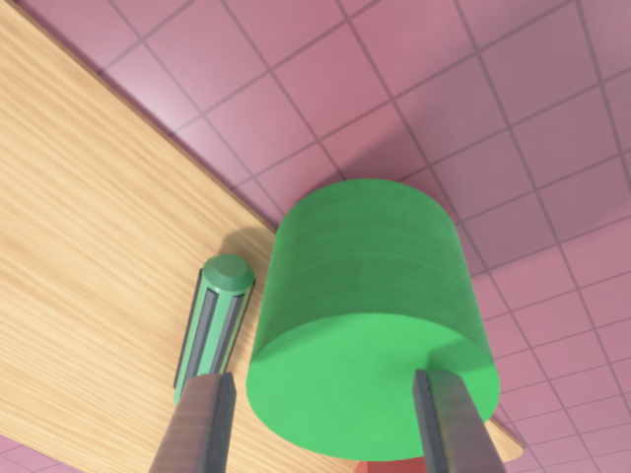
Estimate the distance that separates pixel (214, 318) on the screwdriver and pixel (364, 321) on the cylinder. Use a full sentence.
A straight line from pixel (214, 318) on the screwdriver to pixel (364, 321) on the cylinder would be 70mm long.

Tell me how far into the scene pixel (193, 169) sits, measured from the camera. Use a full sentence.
Pixel (193, 169) has a depth from the camera of 138mm.

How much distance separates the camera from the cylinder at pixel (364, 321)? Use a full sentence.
The z-distance from the camera to the cylinder at pixel (364, 321) is 97mm.

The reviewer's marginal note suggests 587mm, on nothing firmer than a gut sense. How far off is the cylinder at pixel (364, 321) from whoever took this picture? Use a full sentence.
The z-distance from the camera to the cylinder at pixel (364, 321) is 97mm.

